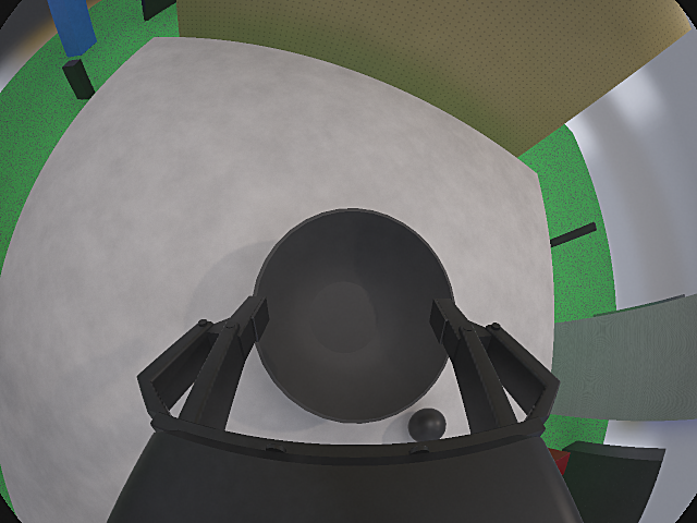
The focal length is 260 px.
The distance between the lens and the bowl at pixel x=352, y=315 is 26.4 cm.
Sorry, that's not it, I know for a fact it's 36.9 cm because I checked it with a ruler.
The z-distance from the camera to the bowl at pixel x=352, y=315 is 36.9 cm.
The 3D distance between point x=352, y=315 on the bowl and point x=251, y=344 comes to 22.1 cm.
